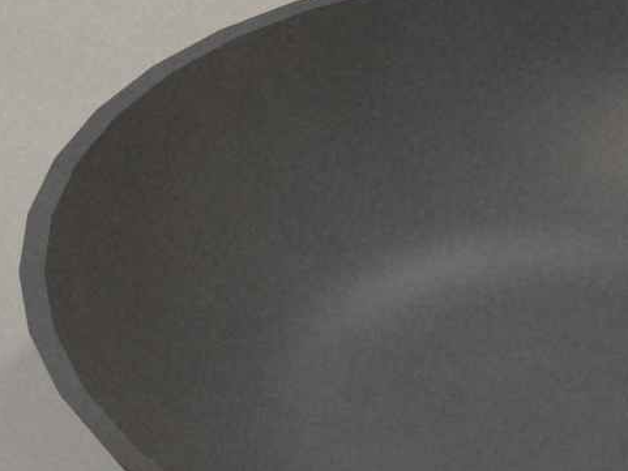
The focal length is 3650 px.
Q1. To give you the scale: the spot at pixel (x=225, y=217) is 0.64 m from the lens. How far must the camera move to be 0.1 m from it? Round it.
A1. 0.54 m

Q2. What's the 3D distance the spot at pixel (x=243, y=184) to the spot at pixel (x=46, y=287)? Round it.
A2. about 0.07 m

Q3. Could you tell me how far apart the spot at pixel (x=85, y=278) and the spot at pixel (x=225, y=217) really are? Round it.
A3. about 0.04 m

